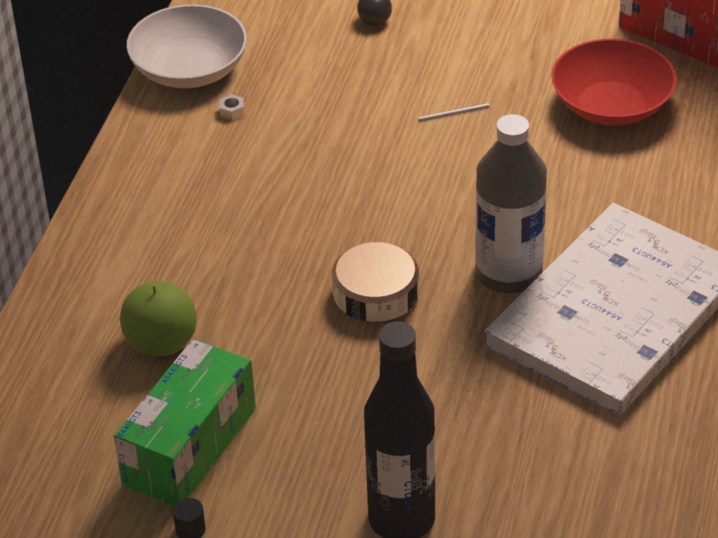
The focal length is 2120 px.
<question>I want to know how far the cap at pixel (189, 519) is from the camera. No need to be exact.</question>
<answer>It's roughly 1.9 metres from the lens.</answer>
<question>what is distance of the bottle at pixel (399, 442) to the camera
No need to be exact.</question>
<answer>That's 1.8 metres.</answer>
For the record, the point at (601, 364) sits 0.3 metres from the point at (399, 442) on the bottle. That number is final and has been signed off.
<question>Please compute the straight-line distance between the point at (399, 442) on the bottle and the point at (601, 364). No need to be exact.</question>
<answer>0.3 metres</answer>
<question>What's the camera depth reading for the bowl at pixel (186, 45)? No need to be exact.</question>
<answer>Depth: 2.5 metres.</answer>
